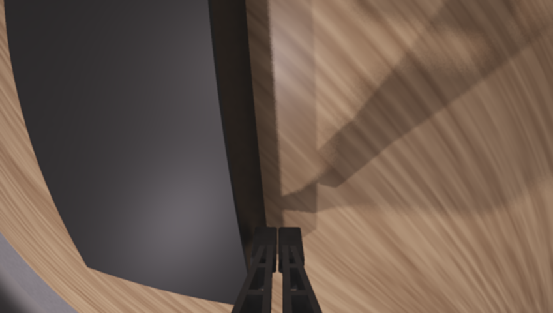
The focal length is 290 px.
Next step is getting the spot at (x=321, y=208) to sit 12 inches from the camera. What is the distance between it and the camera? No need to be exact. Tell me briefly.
Approximately 5 inches.

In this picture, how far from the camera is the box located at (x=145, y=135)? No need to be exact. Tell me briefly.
Maybe 4 inches.

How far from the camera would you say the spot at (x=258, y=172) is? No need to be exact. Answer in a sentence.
It's 5 inches away.

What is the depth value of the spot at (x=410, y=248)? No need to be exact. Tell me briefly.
Approximately 6 inches.

